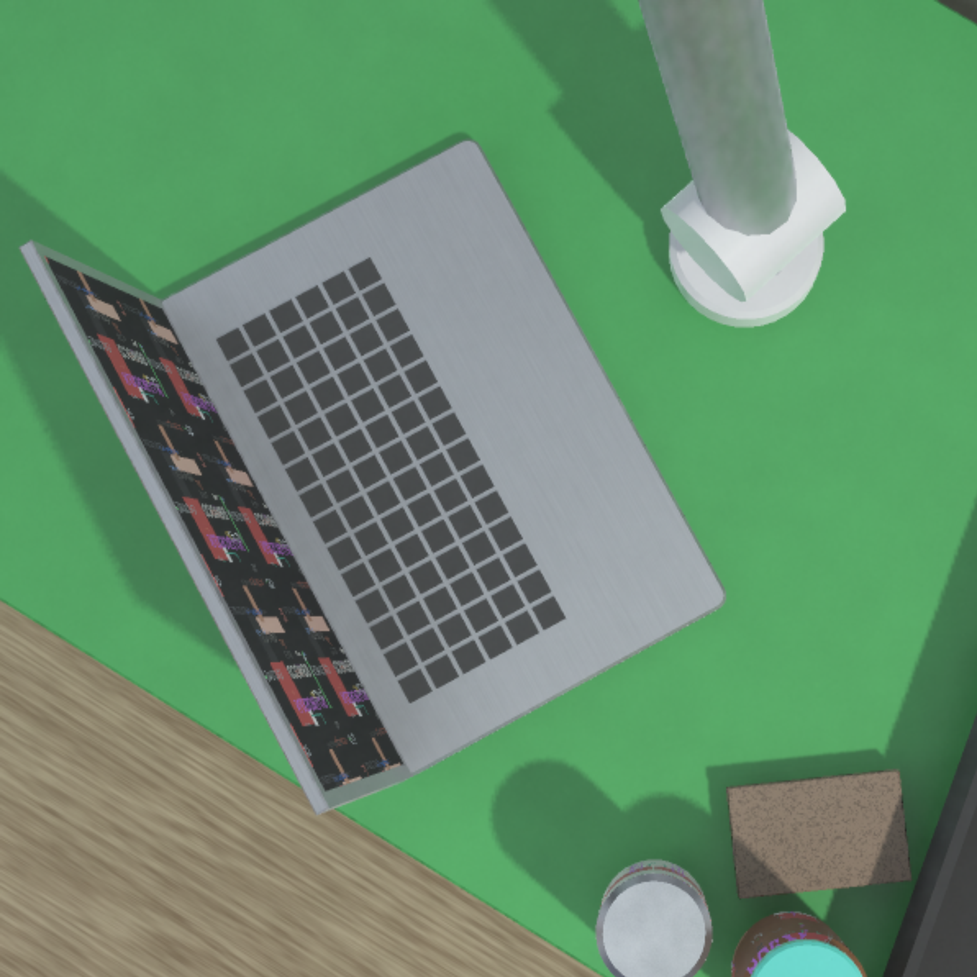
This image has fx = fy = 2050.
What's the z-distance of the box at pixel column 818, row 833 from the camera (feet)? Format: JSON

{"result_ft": 4.1}

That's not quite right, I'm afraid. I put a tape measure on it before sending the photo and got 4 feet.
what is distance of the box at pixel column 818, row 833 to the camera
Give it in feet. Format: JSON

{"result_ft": 4}

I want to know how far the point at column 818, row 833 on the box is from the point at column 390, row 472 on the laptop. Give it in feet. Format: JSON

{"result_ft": 1.1}

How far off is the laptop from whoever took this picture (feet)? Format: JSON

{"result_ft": 4.1}

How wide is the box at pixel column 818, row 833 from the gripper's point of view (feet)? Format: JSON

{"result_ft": 0.2}

